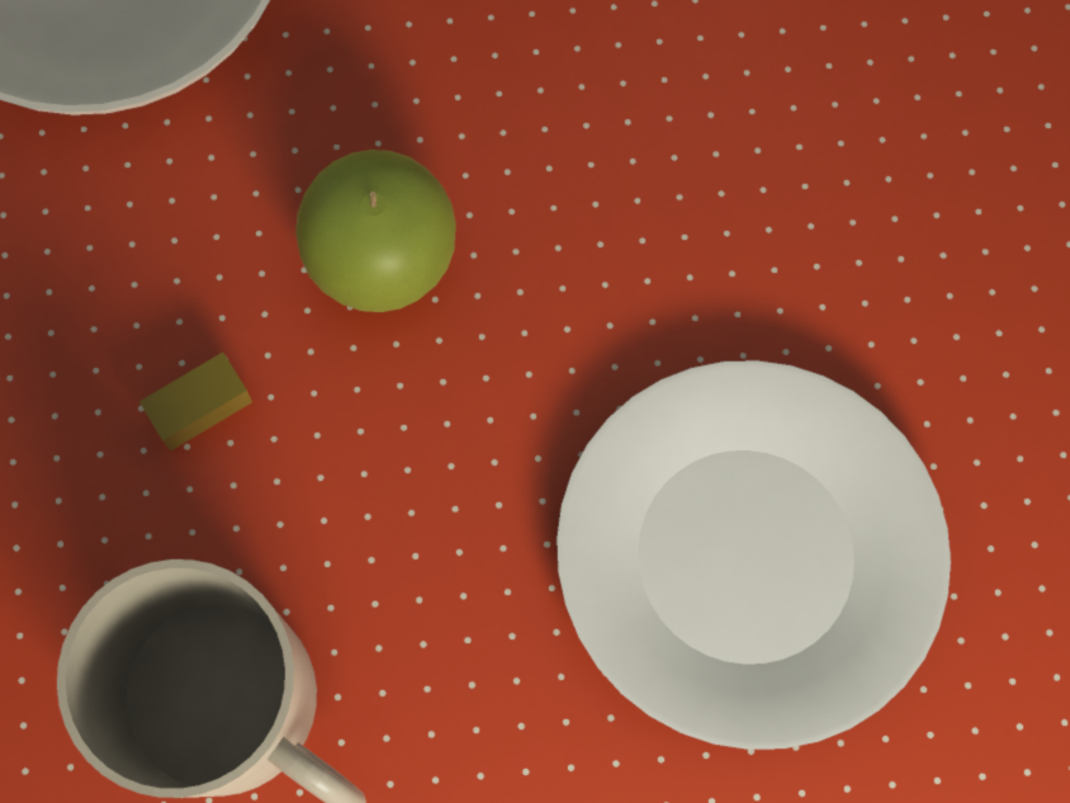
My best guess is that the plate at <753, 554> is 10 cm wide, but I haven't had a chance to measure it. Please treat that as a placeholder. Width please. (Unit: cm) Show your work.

Distance ≈ 63.0 cm
Opposite edges: (558, 555), (948, 555)
Apparent size = 948 - 558 = 390 px
Focal length ≈ 1540 px
True size = distance · apparent size / focal length = 63.0 · 390 / 1540 = 16.0 cm
